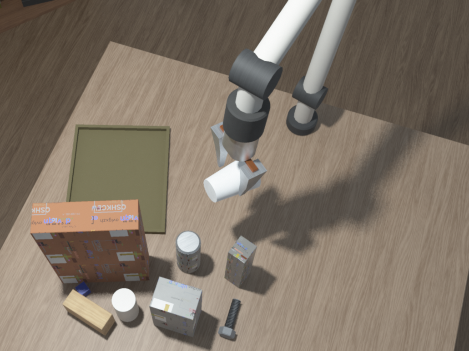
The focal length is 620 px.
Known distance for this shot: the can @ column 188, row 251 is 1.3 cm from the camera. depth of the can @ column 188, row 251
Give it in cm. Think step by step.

1.3 cm can't be right, so I'll go by the picture.
Actual size ~ 5.0 cm
Edges: (176, 251), (200, 251)
Size in the image = 200 - 176 = 24 px
Distance = focal length * actual size / size in the image = 620 * 5.0 / 24 = 129.2 cm
